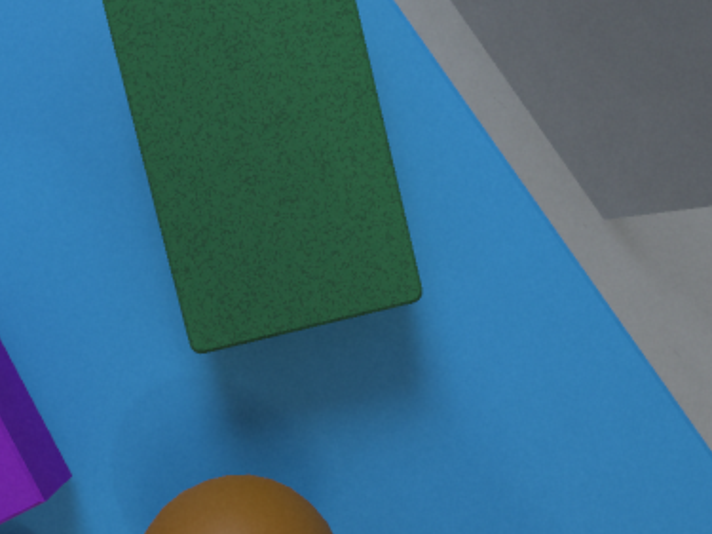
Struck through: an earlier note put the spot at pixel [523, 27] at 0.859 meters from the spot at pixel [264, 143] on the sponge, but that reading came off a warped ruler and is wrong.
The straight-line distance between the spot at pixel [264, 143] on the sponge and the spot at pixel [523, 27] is 0.792 meters.
